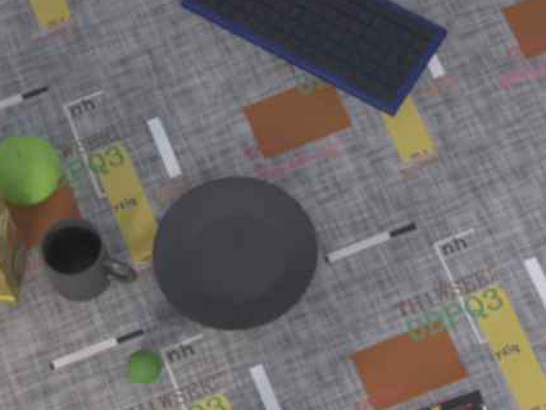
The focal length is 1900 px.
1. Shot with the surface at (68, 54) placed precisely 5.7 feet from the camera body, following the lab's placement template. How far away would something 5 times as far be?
28.5 feet.
